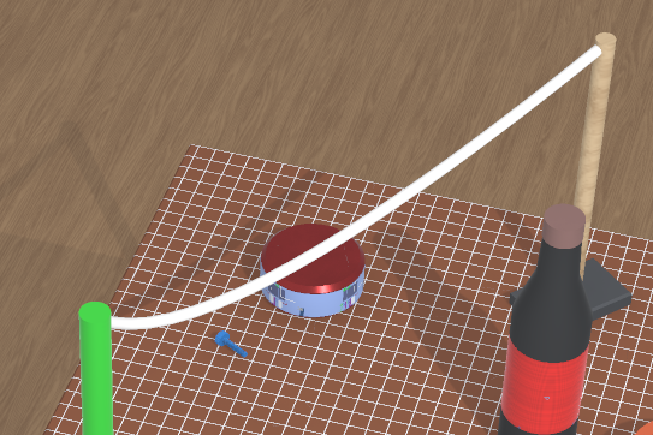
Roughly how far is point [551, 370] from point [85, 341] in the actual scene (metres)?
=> 0.35
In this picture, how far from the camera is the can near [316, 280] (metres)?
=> 2.17
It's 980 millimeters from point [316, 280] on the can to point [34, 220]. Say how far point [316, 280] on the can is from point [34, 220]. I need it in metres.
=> 0.98
